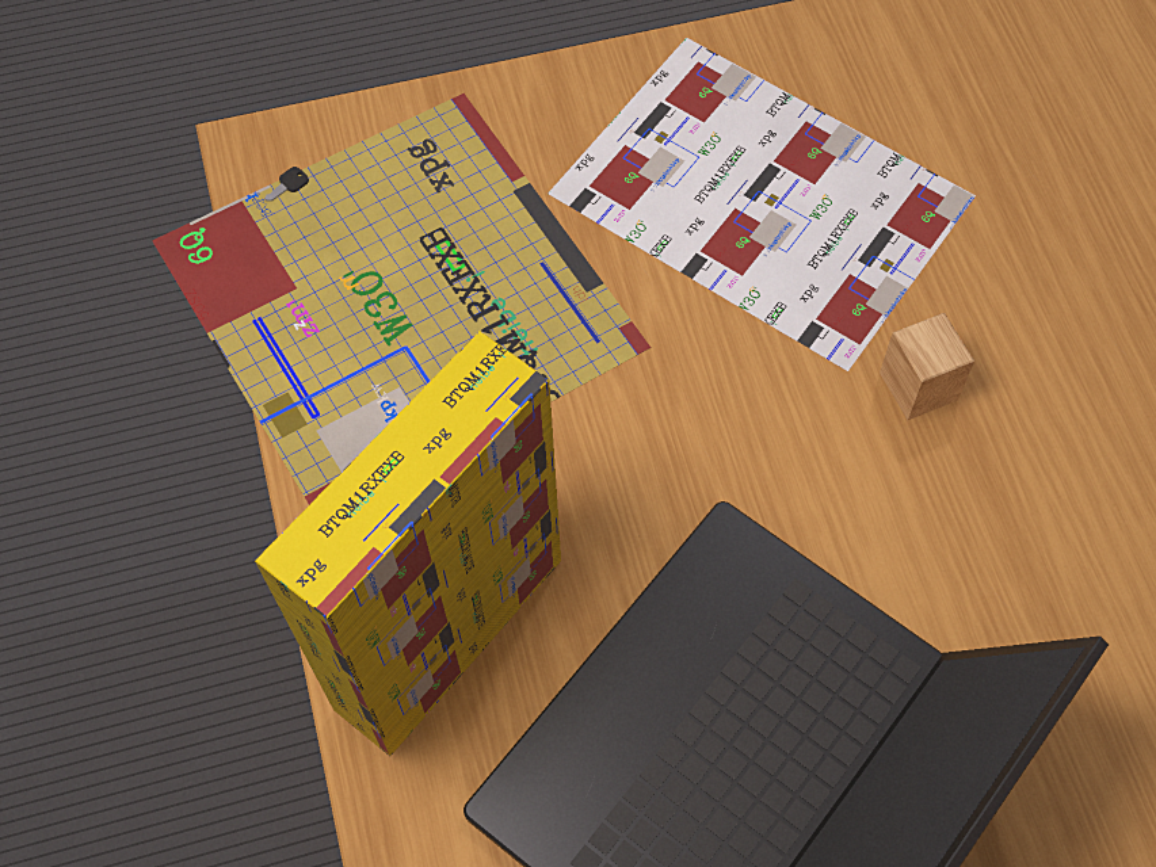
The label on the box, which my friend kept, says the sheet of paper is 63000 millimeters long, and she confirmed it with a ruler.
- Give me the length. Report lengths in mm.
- It looks closer to 295 millimeters, so I'd double-check that 63000 millimeters.
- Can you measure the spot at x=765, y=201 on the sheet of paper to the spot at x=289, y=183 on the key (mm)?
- Approximately 401 millimeters.
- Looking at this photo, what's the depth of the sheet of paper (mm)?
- Approximately 1312 millimeters.
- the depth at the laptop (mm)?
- Approximately 1092 millimeters.
